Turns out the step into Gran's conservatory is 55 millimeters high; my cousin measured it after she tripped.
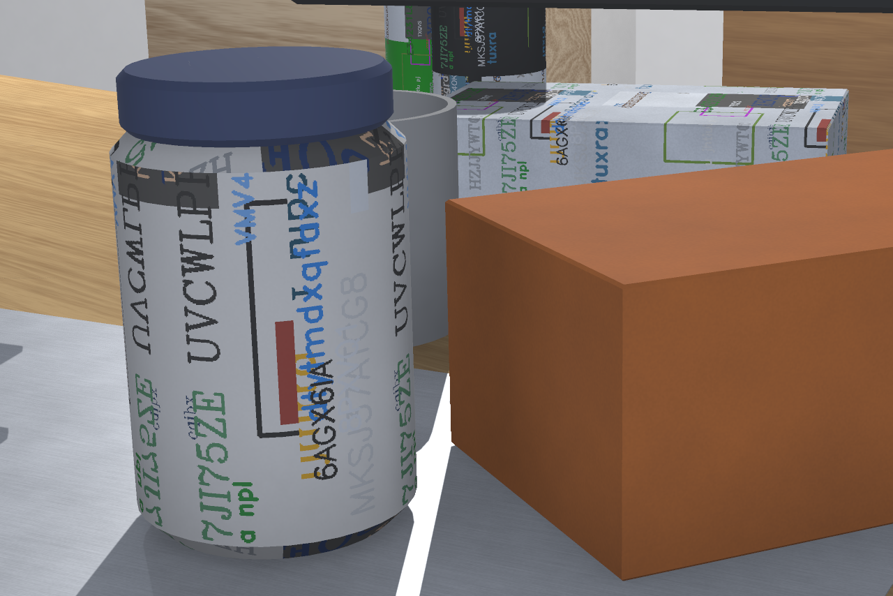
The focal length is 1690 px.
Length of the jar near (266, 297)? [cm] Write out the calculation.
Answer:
Distance ≈ 42.3 cm
Edges: (252, 47), (280, 557)
Apparent size = √((280 - 252)² + (557 - 47)²) = 511 px
True size = distance × apparent size / focal length = 42.3 × 511 / 1690 = 12.8 cm
